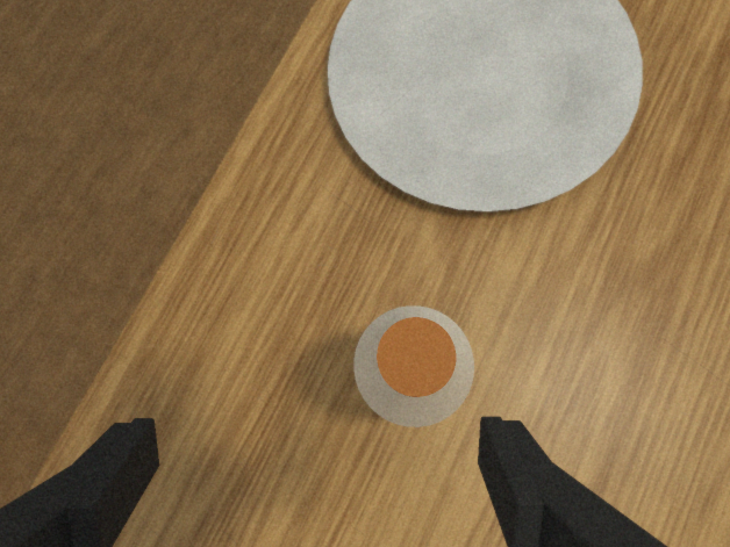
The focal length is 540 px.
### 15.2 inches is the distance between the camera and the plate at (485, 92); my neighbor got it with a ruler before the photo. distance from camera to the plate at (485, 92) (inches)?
15.2

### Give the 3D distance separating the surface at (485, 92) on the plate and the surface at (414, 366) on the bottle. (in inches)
10.4

